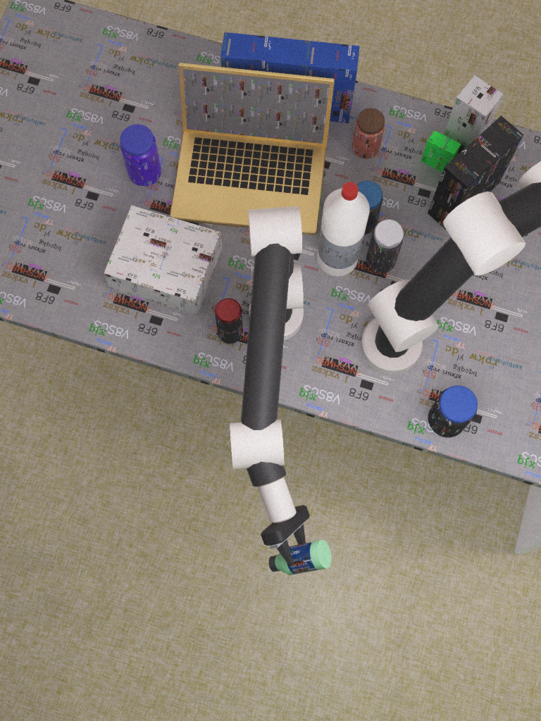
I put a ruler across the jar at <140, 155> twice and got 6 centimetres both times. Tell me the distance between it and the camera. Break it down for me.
Actual span ≈ 6.0 cm (your figure)
Opposite edges: (124, 159), (157, 151)
Span in the image = √((157 − 124)² + (159 − 151)²) = 34 px
Focal length ≈ 960 px
Distance = focal length × actual span ÷ span in the image = 960 × 6.0 ÷ 34 = 169.4 cm
